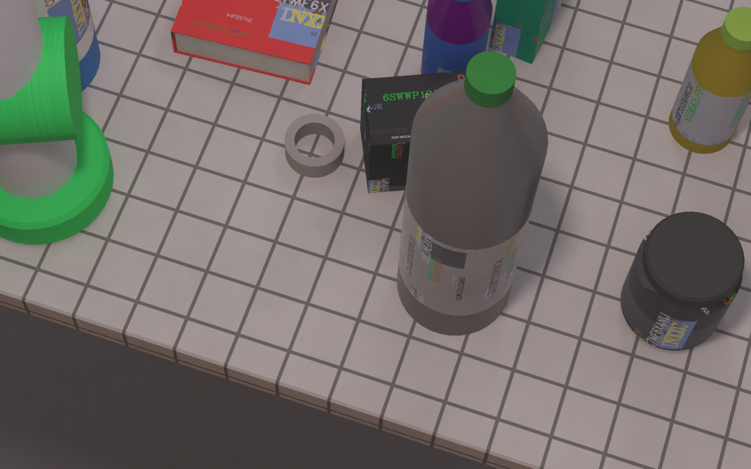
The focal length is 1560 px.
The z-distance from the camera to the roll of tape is 1.255 meters.
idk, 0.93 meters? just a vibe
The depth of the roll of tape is 1.255 meters.
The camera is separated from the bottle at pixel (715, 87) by 1.178 meters.
